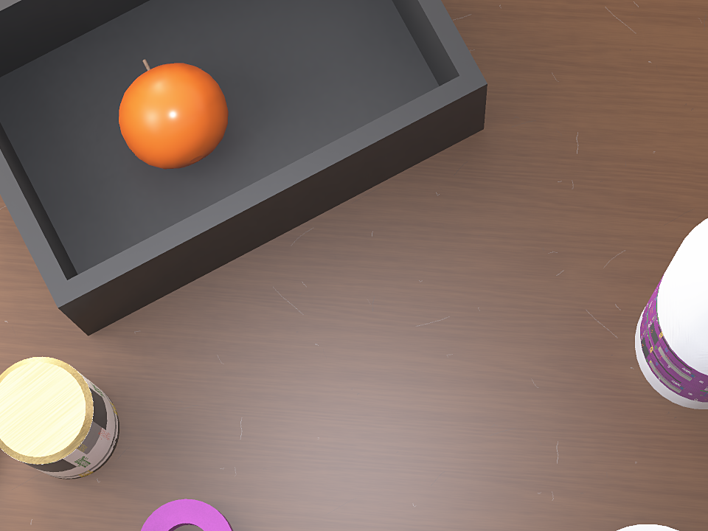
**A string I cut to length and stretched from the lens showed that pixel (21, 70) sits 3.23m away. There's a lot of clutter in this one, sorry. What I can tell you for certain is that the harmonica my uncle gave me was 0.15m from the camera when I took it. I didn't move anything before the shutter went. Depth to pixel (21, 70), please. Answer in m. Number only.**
3.23

